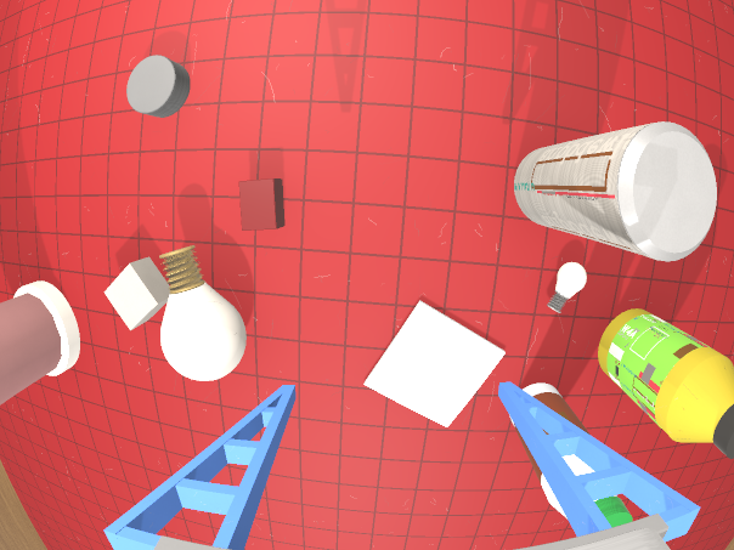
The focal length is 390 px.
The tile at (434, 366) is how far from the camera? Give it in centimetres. 26.8
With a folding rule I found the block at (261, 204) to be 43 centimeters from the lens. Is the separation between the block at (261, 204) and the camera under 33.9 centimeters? no
